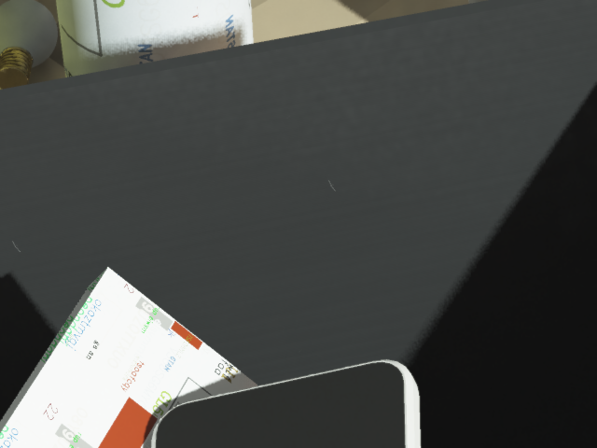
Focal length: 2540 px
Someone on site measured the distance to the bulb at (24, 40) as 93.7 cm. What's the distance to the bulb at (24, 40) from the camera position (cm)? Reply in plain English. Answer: Seen from the camera, the bulb at (24, 40) lies at a depth of 93.7 cm.
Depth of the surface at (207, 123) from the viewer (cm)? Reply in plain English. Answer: The surface at (207, 123) sits 65.5 cm from the camera.
